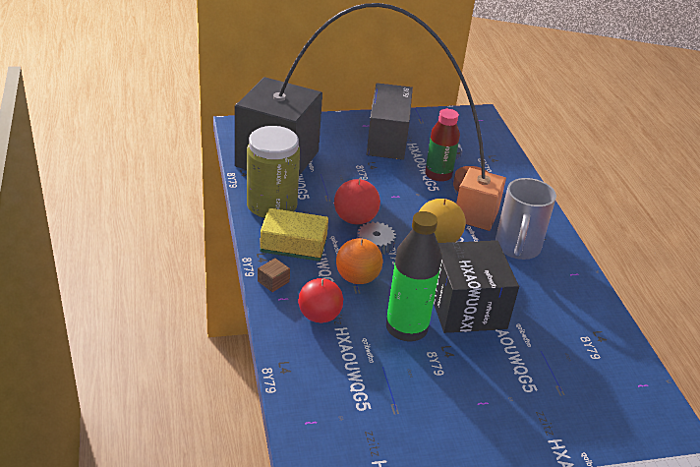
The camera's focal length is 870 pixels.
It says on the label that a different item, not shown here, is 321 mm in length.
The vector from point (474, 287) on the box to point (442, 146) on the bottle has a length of 351 mm.
